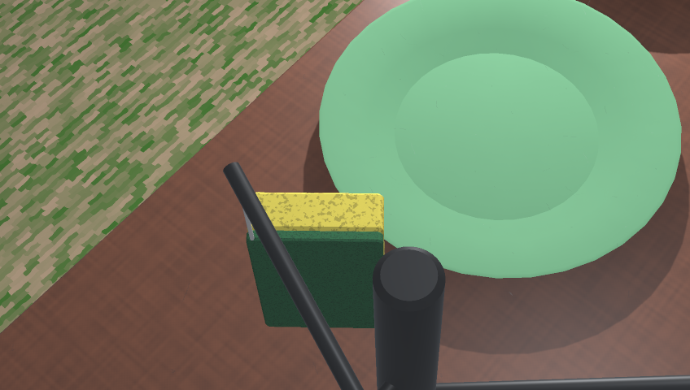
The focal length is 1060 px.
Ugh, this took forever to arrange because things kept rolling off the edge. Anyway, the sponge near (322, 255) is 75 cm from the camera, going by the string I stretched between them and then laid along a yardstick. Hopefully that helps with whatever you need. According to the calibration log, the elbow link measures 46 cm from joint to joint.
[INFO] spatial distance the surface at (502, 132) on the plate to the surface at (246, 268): 29 cm
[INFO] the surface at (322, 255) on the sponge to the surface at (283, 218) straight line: 4 cm
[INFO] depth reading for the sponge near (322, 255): 75 cm
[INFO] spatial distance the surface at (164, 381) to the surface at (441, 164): 34 cm
